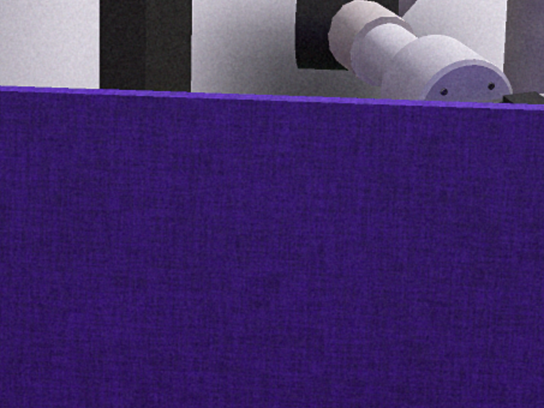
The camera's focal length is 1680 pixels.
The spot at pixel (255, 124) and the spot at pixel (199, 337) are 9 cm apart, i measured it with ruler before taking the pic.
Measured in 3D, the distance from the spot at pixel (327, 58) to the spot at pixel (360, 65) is 4 cm.
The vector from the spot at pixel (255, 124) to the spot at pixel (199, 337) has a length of 9 cm.
